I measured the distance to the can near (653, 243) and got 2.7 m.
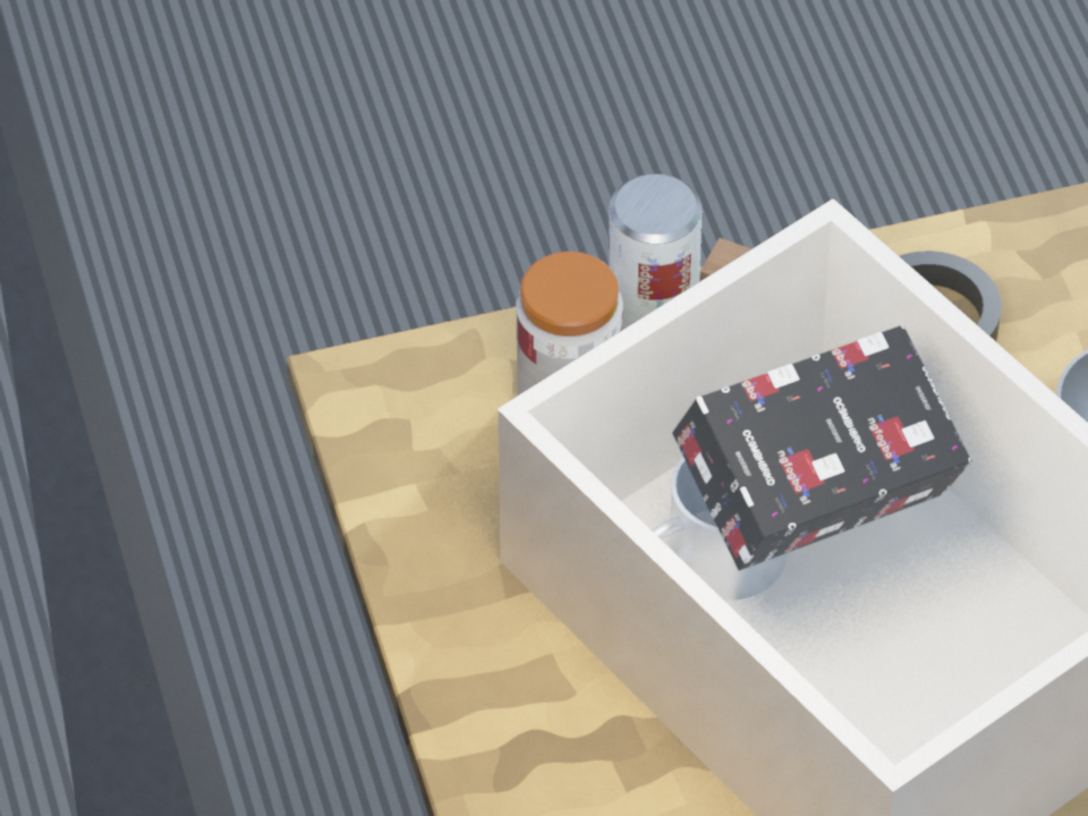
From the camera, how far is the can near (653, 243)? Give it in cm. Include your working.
Distance from the camera = 270.0 cm (given)
There's nothing to calculate: the depth is 270.0 cm.
